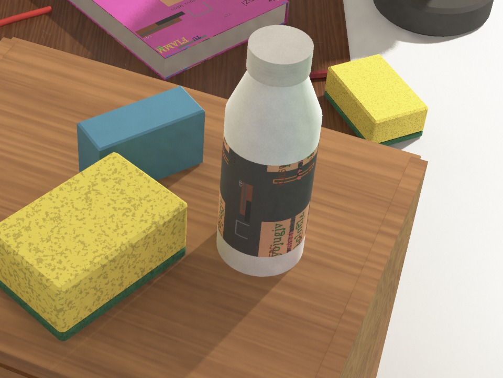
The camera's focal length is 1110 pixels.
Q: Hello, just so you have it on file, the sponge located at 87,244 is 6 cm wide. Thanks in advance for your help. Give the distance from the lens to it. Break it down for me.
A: True size: about 6.0 cm (from the question)
Edge pixels: (52, 190), (128, 295)
Size in the image = sqrt((128 - 52)^2 + (295 - 190)^2) = 130 px
Distance from the camera = focal length * true size / size in the image = 1110 * 6.0 / 130 = 51.2 cm
